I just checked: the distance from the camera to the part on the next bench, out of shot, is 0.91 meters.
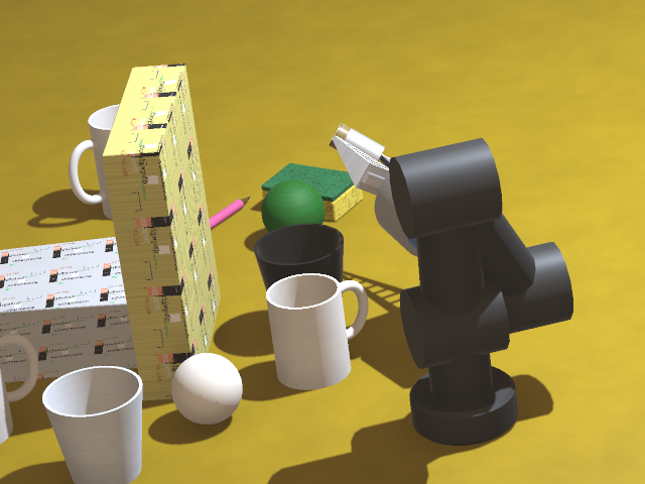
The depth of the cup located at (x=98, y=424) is 2.51 meters.
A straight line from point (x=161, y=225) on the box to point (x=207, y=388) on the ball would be 0.16 meters long.
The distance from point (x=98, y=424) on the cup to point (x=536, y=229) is 0.61 meters.
